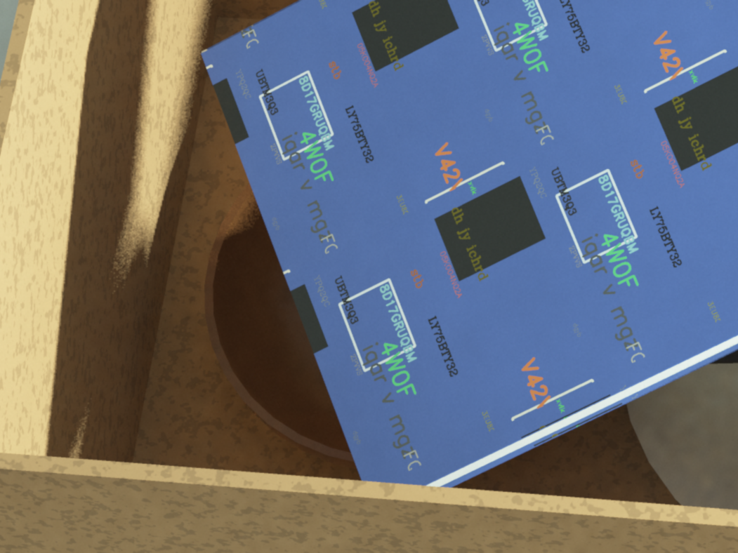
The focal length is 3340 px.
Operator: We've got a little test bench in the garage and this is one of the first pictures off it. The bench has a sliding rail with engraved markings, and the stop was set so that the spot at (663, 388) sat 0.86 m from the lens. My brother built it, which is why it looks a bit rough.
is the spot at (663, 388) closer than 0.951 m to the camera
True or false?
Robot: true
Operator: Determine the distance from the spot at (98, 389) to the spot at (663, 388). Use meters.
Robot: roughly 0.146 m
